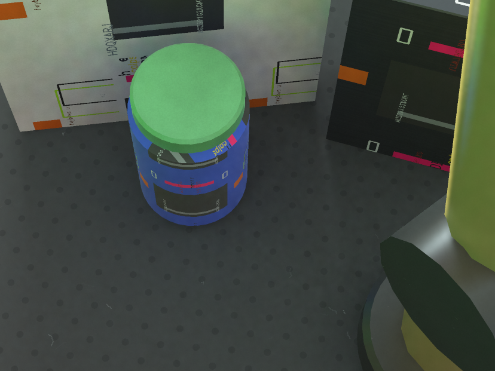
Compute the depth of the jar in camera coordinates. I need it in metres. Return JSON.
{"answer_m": 0.563}
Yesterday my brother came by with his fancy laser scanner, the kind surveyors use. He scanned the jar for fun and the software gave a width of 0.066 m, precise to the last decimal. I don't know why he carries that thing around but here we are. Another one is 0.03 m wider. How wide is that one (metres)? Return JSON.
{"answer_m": 0.096}
